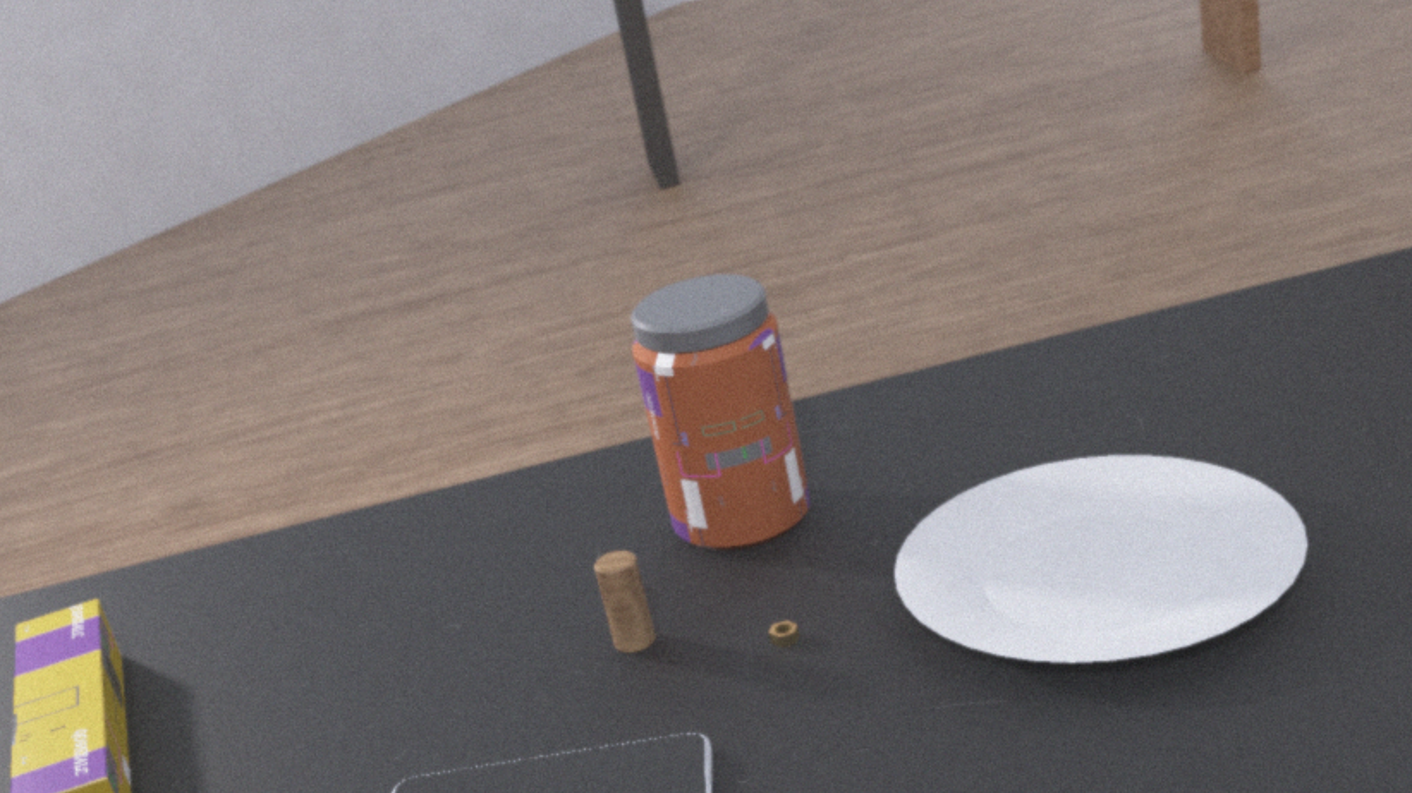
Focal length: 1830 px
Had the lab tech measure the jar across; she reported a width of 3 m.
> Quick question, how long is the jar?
roughly 5.8 inches
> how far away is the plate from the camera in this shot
roughly 35.6 inches
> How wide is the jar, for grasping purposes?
It looks closer to 3 inches, so I'd double-check that 3 m.
